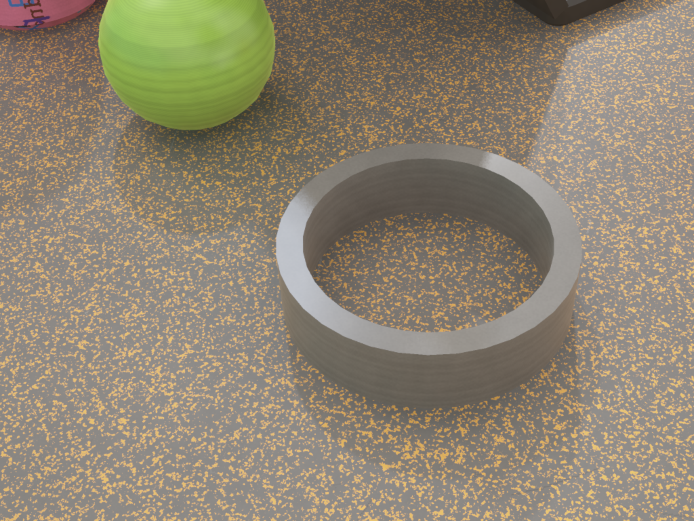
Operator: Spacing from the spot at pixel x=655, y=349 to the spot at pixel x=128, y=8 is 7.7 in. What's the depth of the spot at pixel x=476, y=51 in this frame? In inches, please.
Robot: 15.8 in
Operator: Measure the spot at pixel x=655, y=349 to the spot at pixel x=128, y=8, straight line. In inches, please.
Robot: 7.7 in
